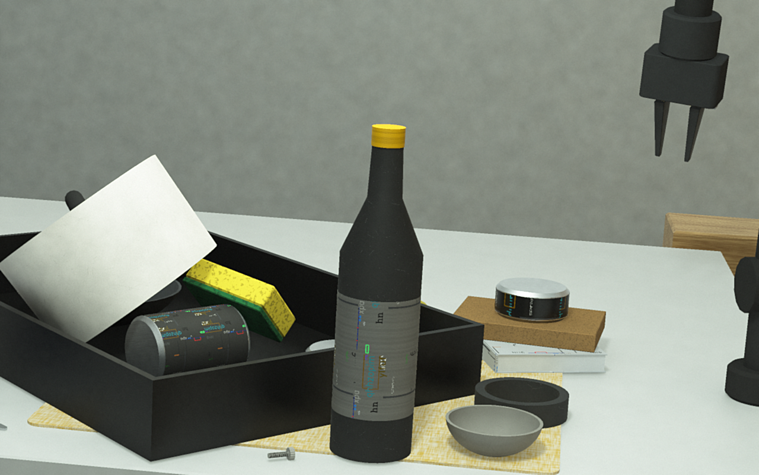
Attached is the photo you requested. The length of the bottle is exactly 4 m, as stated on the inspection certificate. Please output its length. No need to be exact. It looks closer to 0.3 m, so I'd double-check that 4 m.
